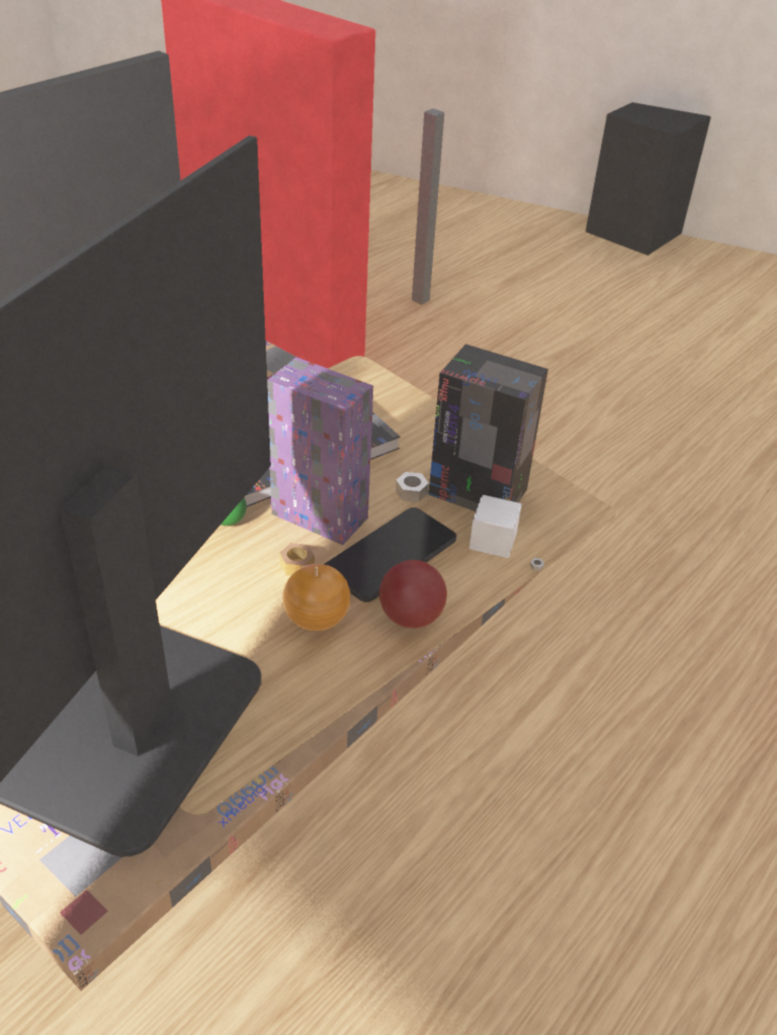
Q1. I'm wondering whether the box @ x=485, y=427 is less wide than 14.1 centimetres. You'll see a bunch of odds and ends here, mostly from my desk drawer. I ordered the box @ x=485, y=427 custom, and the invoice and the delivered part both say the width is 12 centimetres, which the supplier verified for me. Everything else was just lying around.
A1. Yes.

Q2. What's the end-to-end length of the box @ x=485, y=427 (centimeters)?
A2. 18.9

